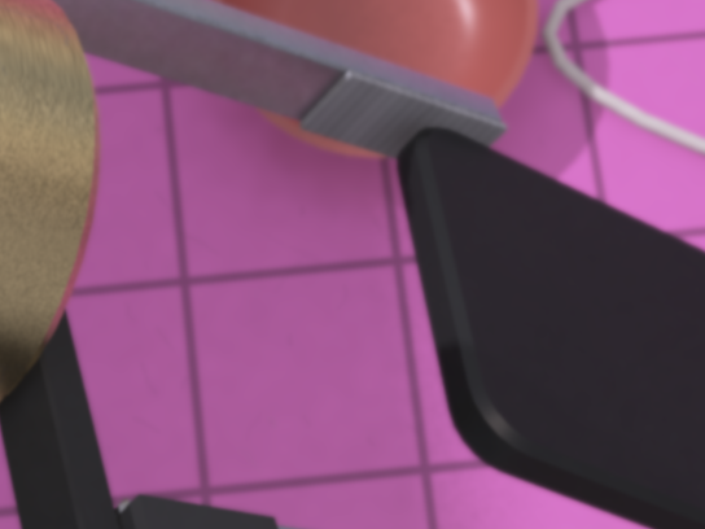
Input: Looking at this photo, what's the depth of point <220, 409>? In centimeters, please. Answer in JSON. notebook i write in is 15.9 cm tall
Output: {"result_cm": 57.9}
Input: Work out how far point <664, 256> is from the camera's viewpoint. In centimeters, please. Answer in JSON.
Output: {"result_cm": 38.2}
